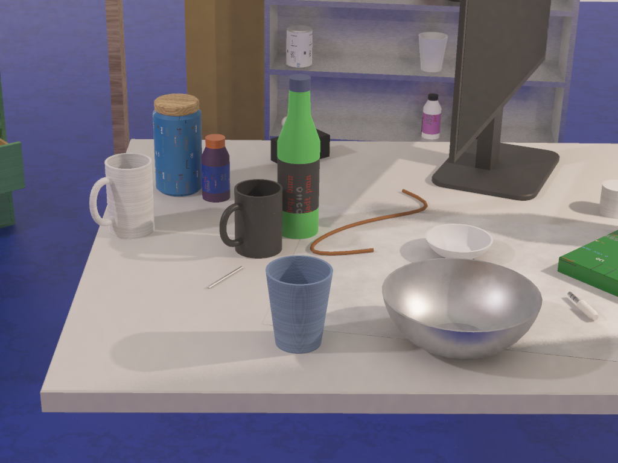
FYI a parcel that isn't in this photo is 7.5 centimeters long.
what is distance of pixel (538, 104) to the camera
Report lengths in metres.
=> 3.44 m.
